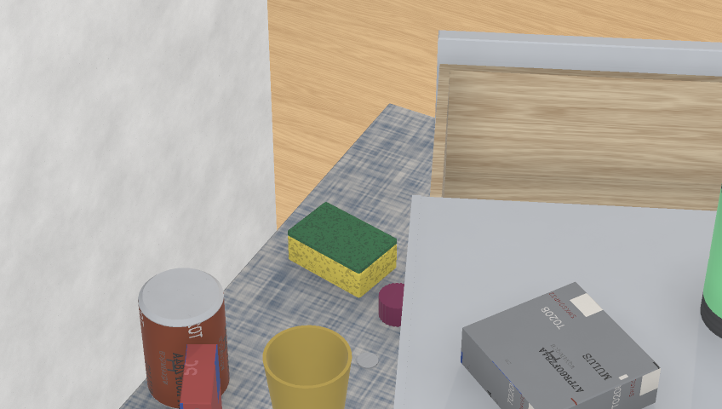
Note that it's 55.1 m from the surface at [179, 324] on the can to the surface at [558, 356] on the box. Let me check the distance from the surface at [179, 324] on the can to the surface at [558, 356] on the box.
That 55.1 m doesn't fit this picture. I'd estimate 55.1 centimeters.
